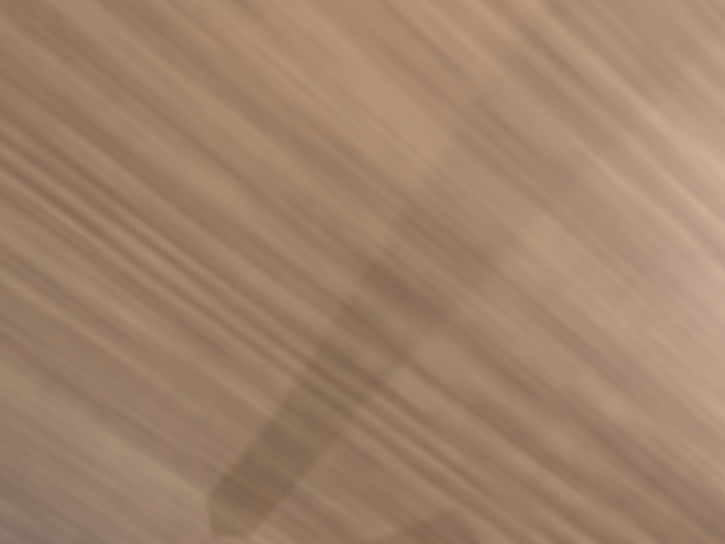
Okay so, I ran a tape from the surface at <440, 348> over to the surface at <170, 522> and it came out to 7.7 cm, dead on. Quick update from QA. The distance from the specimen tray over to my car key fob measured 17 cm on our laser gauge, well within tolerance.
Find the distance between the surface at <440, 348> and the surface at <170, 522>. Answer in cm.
7.7
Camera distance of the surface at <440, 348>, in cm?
15.1
